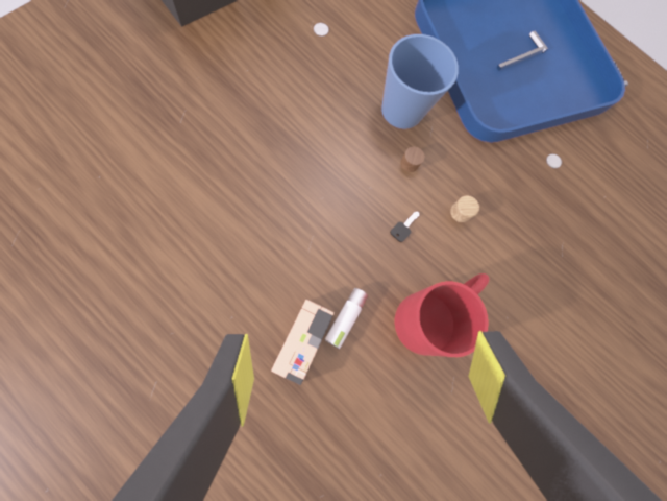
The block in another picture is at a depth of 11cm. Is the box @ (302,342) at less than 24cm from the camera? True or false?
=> False.
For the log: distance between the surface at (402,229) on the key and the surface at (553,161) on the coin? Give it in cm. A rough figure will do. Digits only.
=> 24
